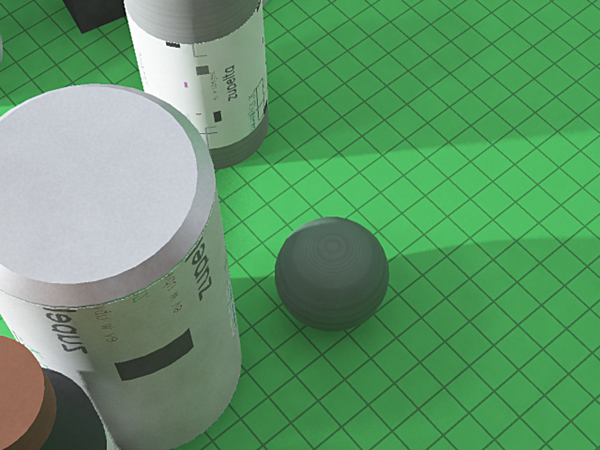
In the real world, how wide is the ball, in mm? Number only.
38
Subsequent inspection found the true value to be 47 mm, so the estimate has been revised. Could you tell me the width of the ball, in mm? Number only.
47
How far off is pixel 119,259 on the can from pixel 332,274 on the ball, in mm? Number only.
131
